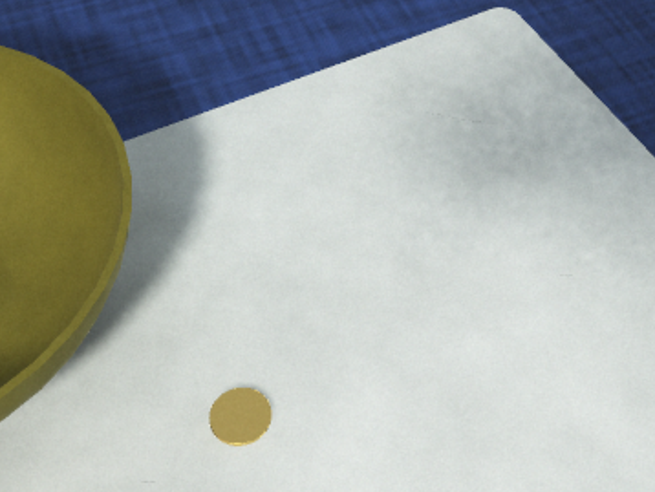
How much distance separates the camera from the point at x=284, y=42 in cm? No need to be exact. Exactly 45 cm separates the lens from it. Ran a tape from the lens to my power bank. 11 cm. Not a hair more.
45

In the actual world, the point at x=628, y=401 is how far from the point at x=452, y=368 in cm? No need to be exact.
6

